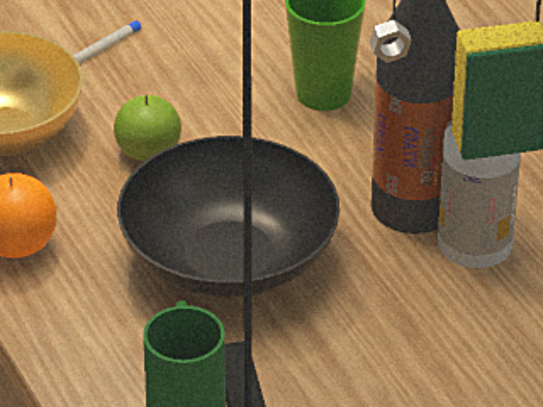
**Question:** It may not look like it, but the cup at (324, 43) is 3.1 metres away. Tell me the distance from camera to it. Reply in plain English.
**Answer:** That's 3.1 metres.

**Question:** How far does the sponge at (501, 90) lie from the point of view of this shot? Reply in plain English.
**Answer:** 2.5 metres from the camera.

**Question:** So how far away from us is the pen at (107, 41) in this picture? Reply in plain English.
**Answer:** Depth: 3.3 metres.

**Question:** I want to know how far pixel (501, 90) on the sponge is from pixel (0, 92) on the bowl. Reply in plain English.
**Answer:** It comes to 0.9 metres.

